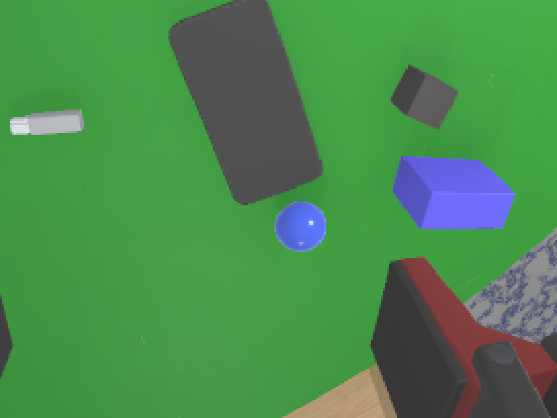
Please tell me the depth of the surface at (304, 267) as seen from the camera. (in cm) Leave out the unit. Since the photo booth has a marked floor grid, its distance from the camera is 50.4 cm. 50.4
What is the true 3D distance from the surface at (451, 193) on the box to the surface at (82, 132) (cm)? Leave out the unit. 30.3
